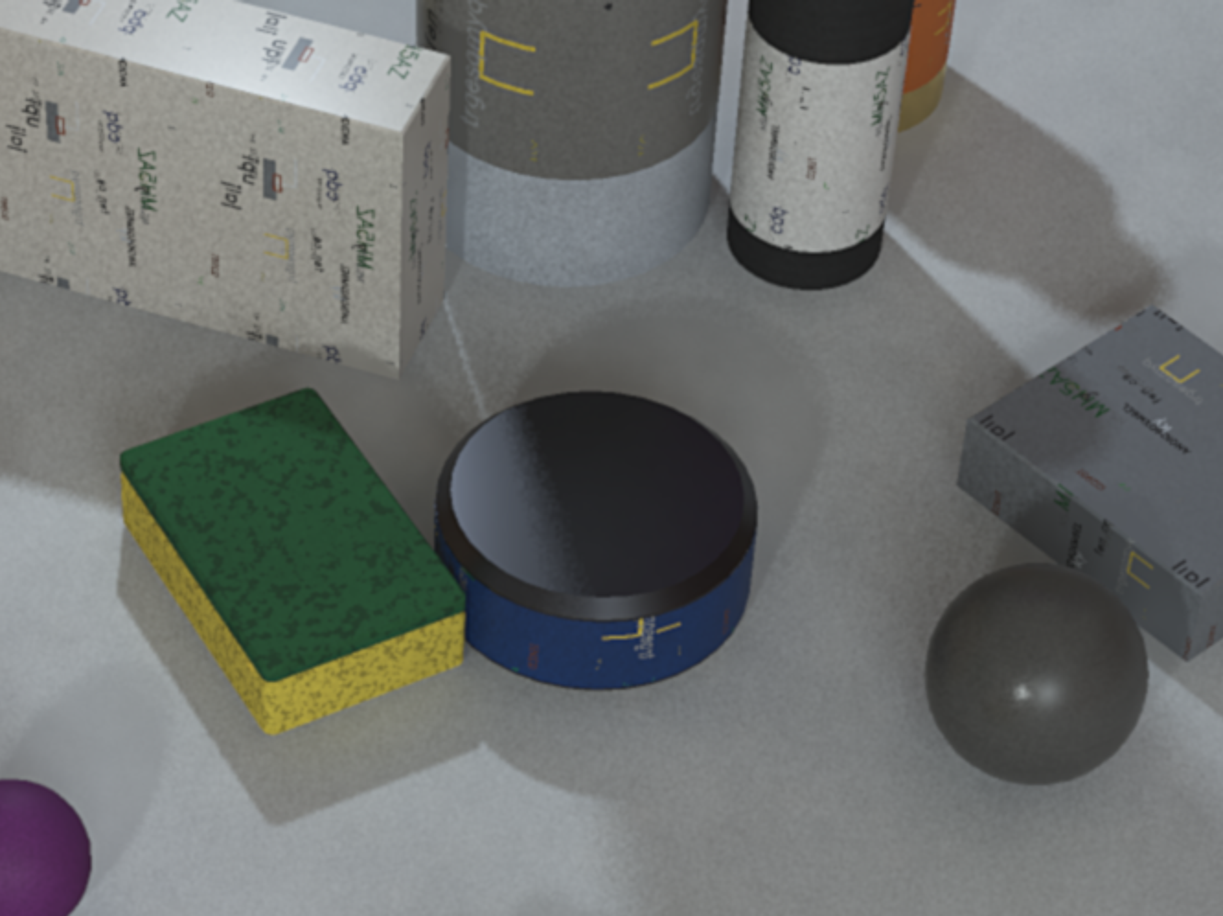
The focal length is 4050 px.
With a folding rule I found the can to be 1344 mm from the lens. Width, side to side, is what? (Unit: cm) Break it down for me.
Depth ≈ 134.4 cm, as given
Edges: (434, 540), (754, 540)
Size in pixels = 754 - 434 = 320 px
Physical size = depth × size in pixels / focal length = 134.4 × 320 / 4050 = 10.6 cm
